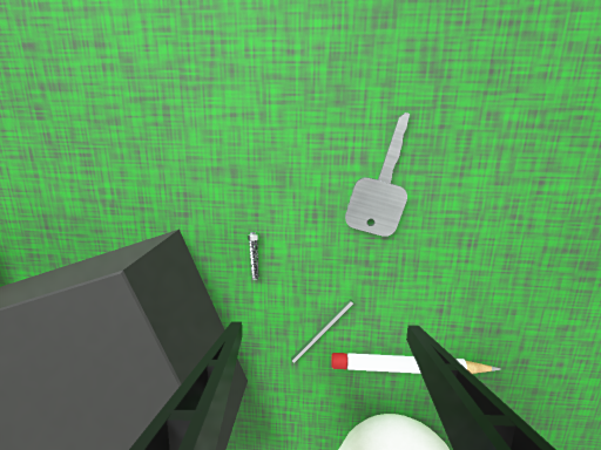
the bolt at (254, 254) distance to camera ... 18 cm
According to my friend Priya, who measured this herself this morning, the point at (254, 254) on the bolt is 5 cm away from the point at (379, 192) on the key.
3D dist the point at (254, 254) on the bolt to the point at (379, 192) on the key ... 5 cm
